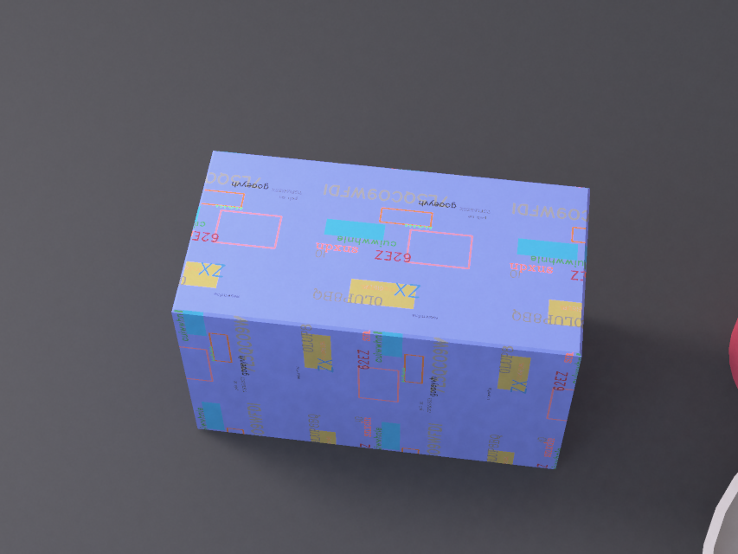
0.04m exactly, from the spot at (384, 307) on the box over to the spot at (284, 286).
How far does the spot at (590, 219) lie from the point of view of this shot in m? ~0.666m.
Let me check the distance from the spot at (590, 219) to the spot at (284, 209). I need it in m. ~0.182m.
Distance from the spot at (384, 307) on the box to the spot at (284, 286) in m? 0.04m.
